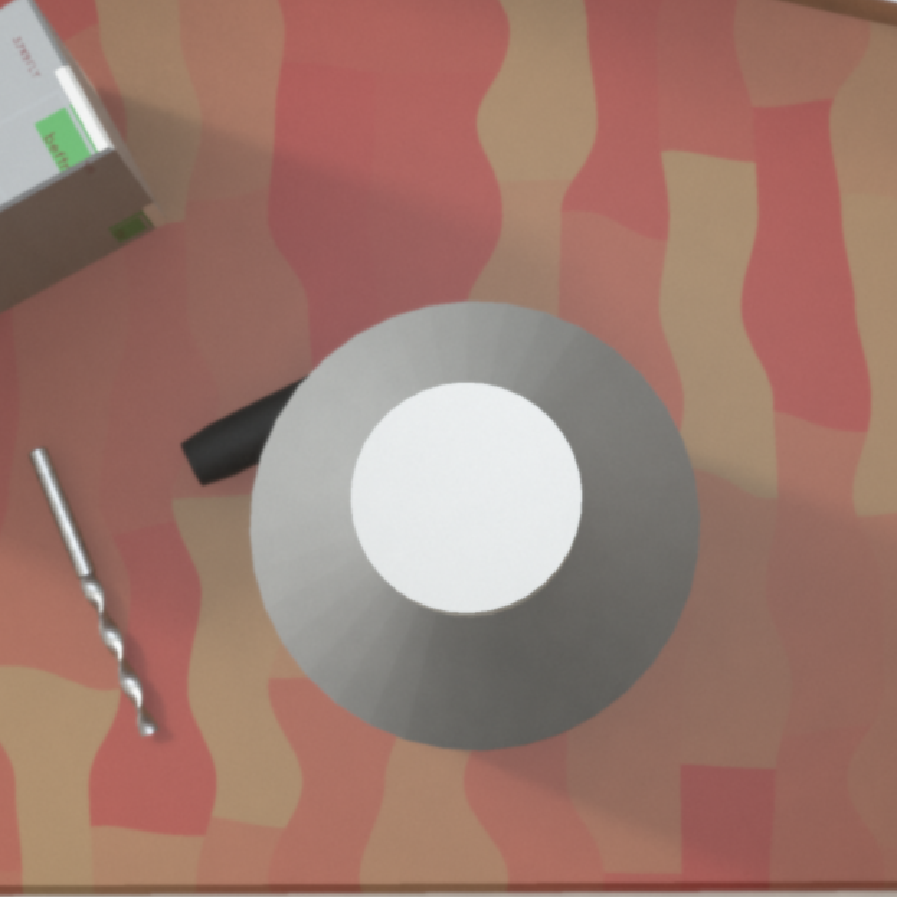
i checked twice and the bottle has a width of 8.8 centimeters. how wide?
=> 8.8 centimeters
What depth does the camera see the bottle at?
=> Approx. 53 centimeters
